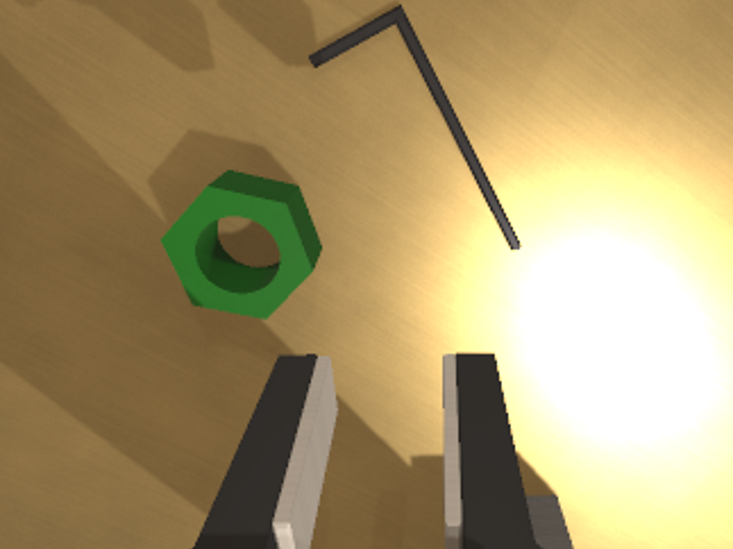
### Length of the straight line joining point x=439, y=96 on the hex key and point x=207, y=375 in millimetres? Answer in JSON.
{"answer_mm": 129}

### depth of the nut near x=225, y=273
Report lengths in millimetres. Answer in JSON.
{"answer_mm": 188}

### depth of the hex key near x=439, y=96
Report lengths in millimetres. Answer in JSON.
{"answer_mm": 167}

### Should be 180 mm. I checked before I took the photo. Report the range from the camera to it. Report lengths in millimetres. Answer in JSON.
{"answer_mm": 180}

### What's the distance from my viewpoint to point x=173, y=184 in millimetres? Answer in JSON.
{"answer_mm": 204}

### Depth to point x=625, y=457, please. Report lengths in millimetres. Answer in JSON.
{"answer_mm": 238}

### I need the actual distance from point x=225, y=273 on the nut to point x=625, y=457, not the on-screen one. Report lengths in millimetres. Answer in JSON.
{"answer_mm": 182}

